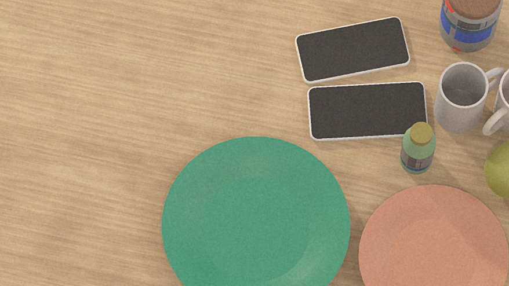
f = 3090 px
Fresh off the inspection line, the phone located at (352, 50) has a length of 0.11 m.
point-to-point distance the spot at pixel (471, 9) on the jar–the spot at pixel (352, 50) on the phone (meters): 0.15
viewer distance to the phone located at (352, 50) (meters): 3.11
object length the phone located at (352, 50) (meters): 0.11
